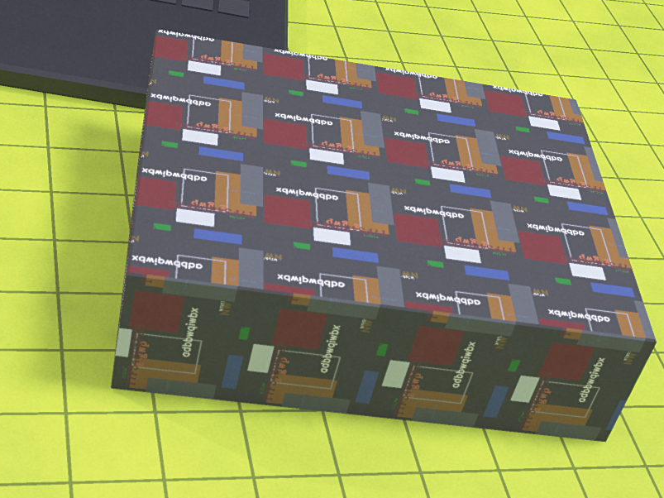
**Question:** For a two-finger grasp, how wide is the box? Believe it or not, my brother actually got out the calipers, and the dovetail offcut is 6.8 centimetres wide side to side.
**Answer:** 19.4 centimetres

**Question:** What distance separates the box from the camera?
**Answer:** 48.1 centimetres

